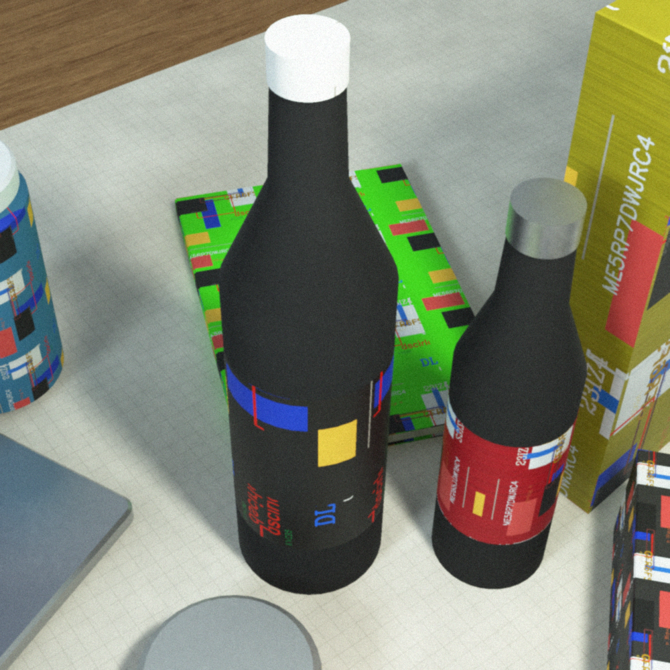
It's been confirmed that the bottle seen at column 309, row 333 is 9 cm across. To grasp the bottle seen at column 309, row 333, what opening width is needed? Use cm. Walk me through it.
Real span: about 9.0 cm, as given
No estimate is needed, so the answer is 9.0 cm.
